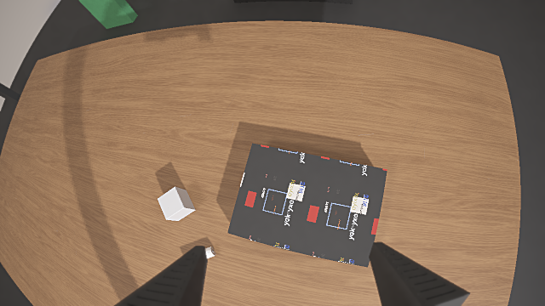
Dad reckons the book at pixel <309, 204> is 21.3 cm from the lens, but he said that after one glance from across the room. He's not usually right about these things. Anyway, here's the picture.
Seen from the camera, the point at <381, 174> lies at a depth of 29.4 cm.
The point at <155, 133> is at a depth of 41.9 cm.
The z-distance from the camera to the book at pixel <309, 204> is 30.1 cm.
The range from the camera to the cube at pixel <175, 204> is 33.3 cm.
